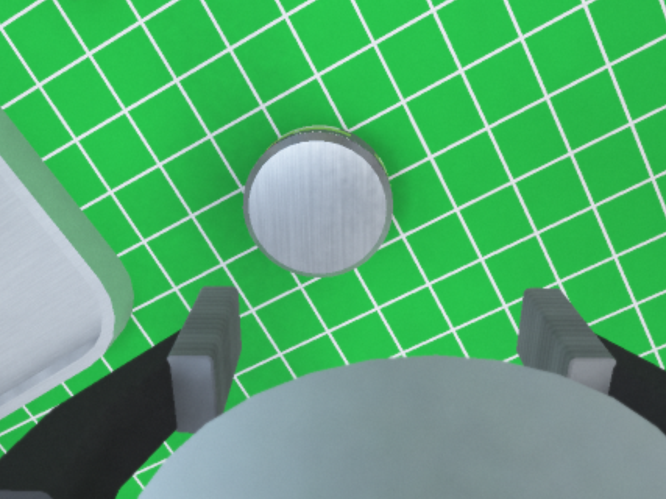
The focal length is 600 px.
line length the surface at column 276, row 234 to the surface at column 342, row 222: 3.8 cm
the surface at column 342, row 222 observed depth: 33.5 cm
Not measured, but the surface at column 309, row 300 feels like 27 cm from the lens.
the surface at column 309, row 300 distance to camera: 39 cm
